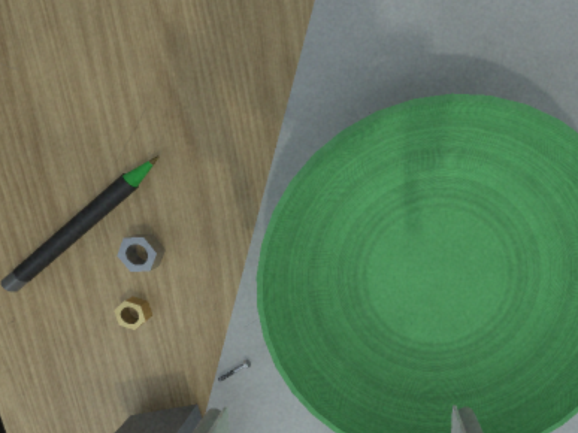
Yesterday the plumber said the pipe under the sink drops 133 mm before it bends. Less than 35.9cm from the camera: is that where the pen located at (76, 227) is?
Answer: yes
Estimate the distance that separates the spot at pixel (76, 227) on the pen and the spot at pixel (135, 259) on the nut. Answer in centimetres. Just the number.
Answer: 3.3
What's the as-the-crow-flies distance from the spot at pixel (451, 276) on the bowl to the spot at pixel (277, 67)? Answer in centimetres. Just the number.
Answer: 14.6
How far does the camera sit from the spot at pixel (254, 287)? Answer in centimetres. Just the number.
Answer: 24.1
